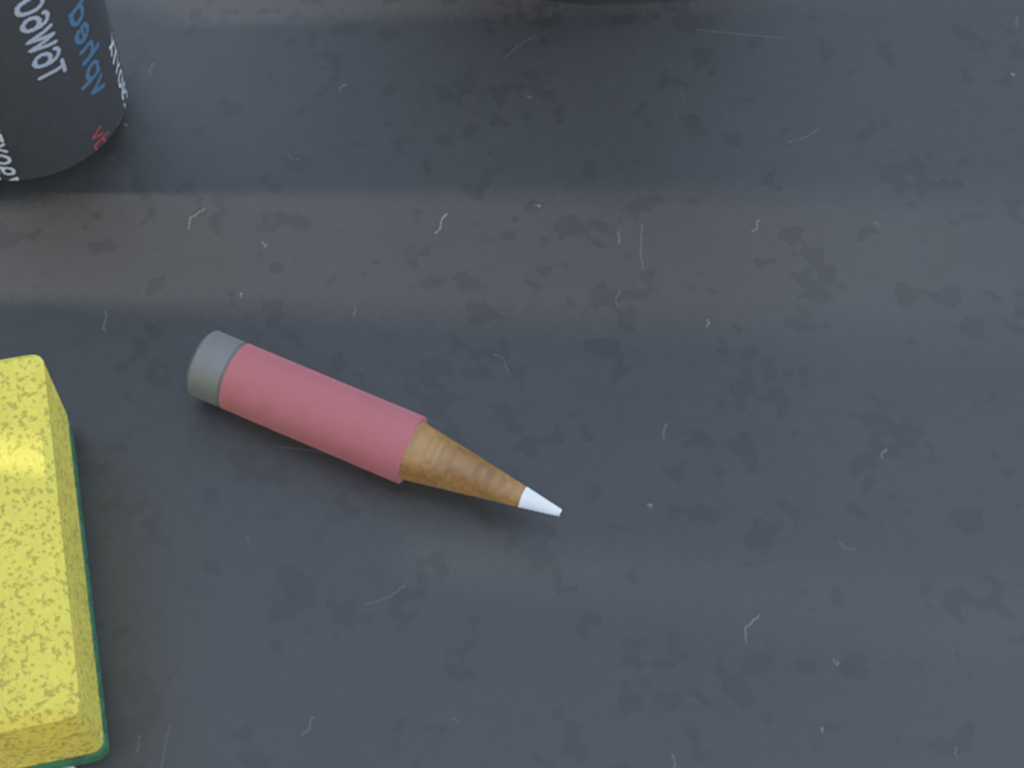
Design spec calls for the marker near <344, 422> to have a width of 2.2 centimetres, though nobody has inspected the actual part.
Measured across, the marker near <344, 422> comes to 1.8 centimetres.
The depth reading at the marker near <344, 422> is 36.7 centimetres.
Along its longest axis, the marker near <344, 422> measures 10.3 centimetres.
